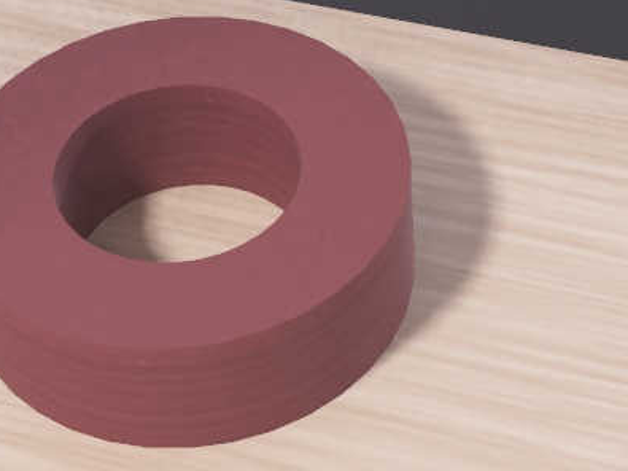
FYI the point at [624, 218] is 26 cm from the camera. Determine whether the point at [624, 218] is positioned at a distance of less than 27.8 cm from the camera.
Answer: yep
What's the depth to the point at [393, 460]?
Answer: 23.7 cm
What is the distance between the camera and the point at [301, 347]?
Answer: 23.4 cm
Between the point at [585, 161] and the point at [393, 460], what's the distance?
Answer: 5.1 cm
